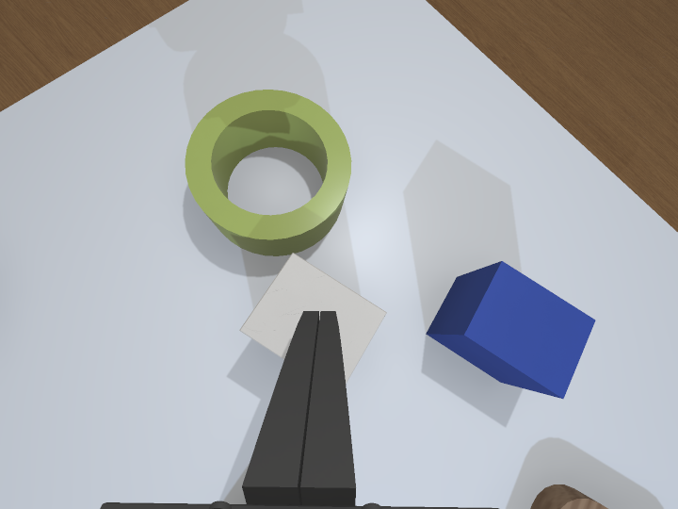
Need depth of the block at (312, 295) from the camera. 18.2 centimeters
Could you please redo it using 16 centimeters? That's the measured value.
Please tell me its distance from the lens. 16 centimeters
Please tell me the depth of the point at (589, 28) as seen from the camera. 114.4 centimeters
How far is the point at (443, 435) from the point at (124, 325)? 21 centimeters
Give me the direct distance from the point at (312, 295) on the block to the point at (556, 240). 19.9 centimeters
